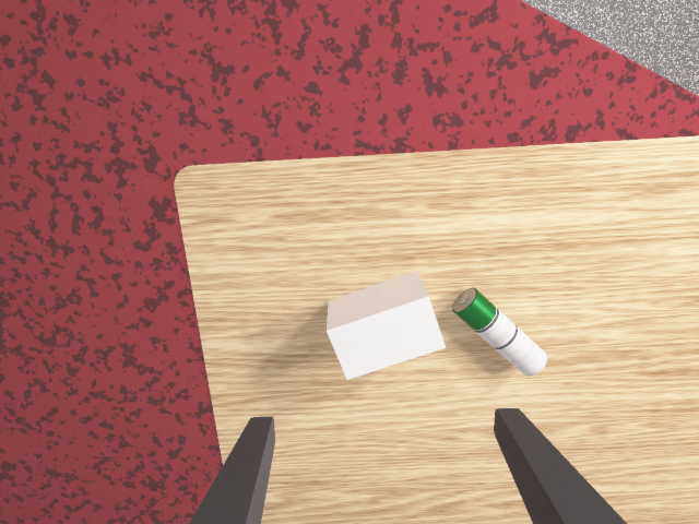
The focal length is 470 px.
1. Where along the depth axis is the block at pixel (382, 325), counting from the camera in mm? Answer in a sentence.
The block at pixel (382, 325) sits about 271 mm away.
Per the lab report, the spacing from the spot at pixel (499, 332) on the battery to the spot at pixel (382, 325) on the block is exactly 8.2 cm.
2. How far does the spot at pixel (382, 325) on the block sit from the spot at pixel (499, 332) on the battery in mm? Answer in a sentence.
It's 82 mm.
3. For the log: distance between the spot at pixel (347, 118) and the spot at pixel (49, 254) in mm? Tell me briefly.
Straight line: 209 mm.
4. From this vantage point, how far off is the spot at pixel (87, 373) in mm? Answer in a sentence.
The depth is 328 mm.
